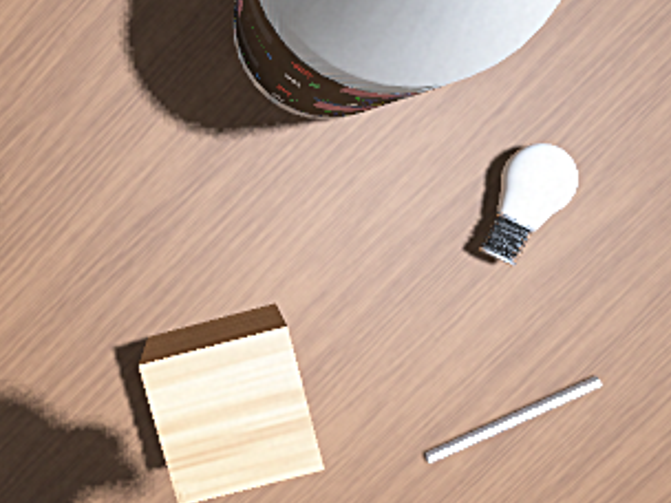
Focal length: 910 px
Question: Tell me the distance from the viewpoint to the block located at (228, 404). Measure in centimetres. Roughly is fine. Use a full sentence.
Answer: The camera depth at the block located at (228, 404) is 28 centimetres.

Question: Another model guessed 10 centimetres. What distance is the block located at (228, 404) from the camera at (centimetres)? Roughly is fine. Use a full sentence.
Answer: The distance from the camera to the block located at (228, 404) is 28 centimetres.

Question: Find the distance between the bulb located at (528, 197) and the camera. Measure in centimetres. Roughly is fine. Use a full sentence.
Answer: The range from the camera to the bulb located at (528, 197) is 31 centimetres.

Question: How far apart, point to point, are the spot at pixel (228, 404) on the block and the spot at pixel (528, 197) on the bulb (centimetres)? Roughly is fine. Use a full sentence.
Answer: In the real scene, the spot at pixel (228, 404) on the block and the spot at pixel (528, 197) on the bulb are separated by 12 centimetres, point to point.

